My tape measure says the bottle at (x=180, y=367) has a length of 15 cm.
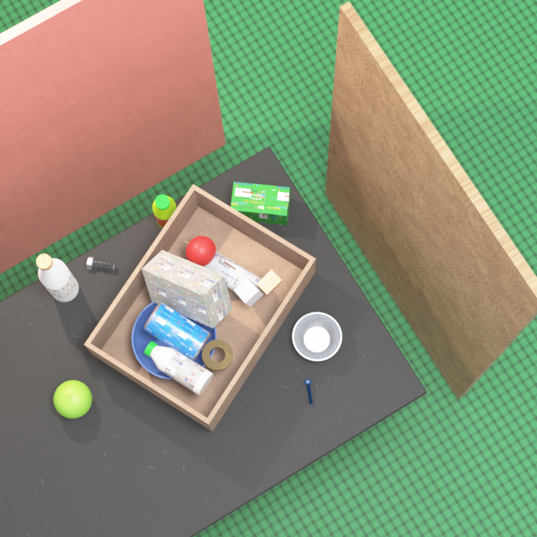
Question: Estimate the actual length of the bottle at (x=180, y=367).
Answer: From what you told me, 15 cm.

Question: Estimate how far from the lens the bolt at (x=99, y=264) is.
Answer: The depth is 272 cm.

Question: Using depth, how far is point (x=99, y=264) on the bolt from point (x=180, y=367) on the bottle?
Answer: It comes to 33 cm.

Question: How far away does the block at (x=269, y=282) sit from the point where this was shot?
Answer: That's 264 cm.

